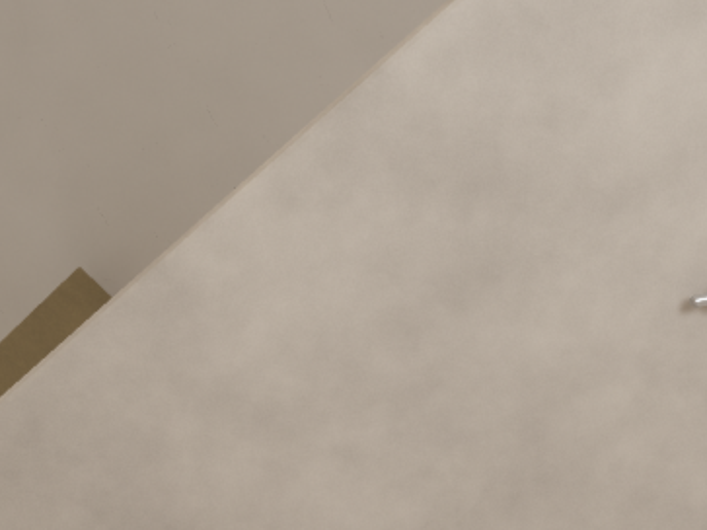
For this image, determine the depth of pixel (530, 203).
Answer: 30.1 cm or so.
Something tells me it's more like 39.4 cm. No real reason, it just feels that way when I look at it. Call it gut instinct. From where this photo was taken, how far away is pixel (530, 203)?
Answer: 30.1 cm from the camera.
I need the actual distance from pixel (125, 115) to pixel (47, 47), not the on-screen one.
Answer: About 15.2 cm apart.
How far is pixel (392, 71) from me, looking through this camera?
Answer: I'd say 28.2 cm.
